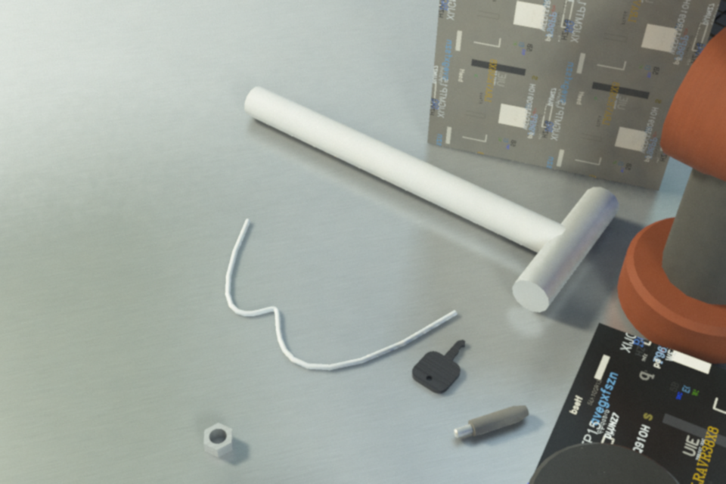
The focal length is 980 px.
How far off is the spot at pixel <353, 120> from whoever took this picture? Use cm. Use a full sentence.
The z-distance from the camera to the spot at pixel <353, 120> is 78.7 cm.
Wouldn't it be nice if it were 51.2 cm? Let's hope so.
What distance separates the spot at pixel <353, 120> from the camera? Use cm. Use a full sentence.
The range from the camera to the spot at pixel <353, 120> is 78.7 cm.
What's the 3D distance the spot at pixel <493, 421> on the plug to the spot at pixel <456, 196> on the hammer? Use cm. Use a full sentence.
A string stretched from the spot at pixel <493, 421> on the plug to the spot at pixel <456, 196> on the hammer would measure 18.2 cm.
